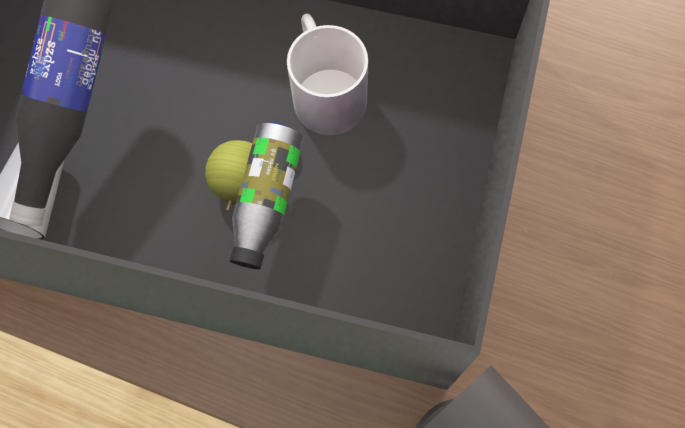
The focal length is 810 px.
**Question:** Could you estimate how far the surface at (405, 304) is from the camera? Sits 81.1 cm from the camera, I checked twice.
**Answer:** 81.1 cm

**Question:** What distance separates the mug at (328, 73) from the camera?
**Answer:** about 89.1 cm

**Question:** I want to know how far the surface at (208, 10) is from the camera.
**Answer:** about 92.4 cm

